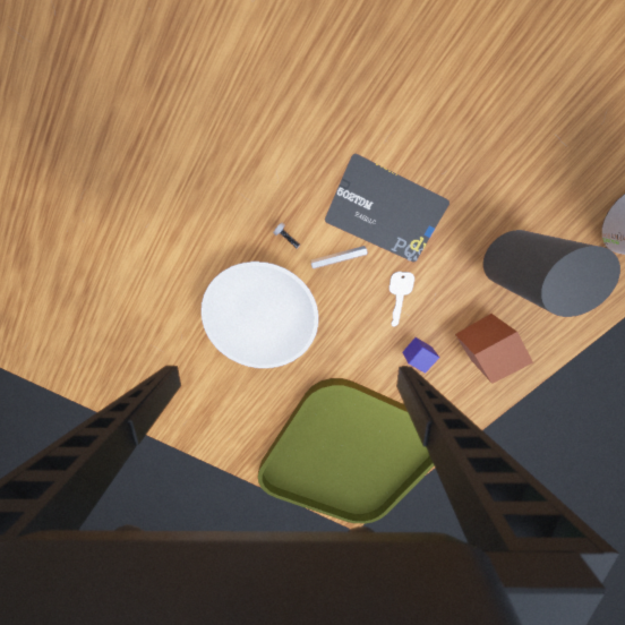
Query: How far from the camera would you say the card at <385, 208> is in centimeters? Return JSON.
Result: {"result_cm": 22.9}
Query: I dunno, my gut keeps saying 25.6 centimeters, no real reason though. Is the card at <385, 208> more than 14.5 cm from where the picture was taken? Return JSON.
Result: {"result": true}
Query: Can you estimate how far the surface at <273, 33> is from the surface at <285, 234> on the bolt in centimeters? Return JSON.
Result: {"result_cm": 12.7}
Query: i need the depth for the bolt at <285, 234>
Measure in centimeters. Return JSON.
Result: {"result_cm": 23}
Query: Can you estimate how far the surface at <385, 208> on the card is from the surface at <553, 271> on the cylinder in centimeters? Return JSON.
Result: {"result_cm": 11.8}
